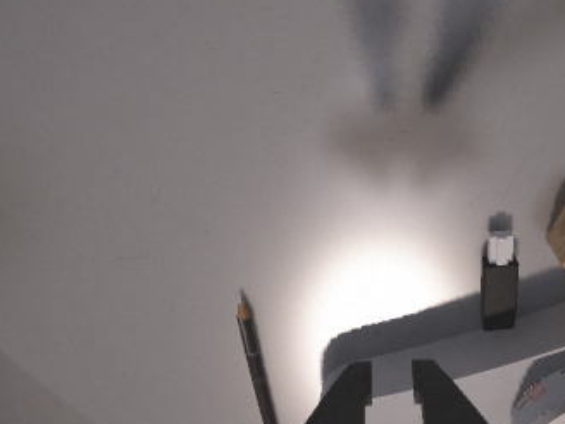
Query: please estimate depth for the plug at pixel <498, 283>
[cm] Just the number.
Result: 22.6
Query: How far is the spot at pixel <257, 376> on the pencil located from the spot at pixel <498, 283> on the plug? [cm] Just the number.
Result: 15
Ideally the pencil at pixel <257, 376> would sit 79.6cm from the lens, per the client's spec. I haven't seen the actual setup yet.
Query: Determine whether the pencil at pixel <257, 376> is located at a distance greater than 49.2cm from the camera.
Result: no
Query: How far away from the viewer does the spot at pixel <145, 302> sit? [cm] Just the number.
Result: 29.6
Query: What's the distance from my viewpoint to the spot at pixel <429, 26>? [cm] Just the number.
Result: 20
